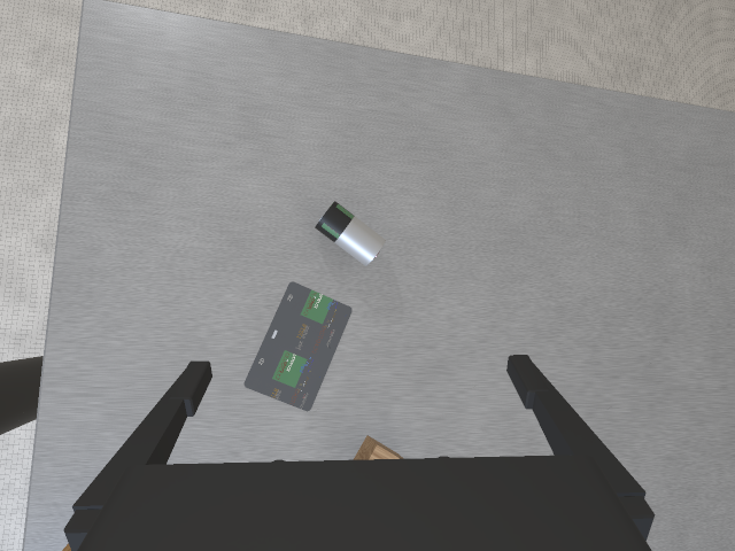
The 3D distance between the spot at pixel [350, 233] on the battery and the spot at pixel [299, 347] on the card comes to 10 cm.
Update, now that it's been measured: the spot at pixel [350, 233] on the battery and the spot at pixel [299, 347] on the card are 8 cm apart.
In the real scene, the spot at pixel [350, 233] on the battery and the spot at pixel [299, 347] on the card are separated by 8 cm, point to point.
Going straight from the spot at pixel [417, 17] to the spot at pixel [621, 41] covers 57 cm.
